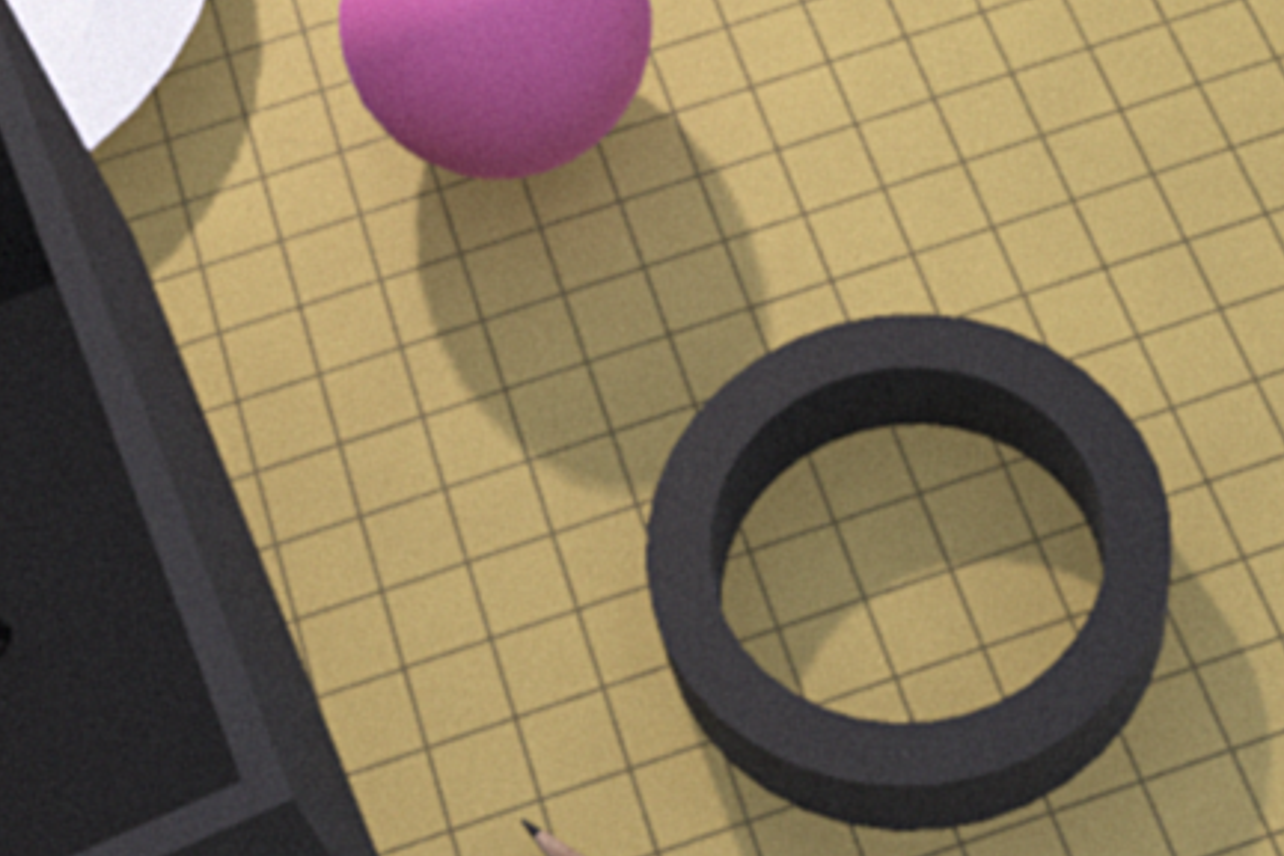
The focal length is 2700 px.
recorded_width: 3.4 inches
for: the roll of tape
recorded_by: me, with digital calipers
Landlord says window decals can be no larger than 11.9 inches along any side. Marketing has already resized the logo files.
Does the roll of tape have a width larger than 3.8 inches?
nope
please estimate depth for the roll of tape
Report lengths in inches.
18.6 inches from the camera.
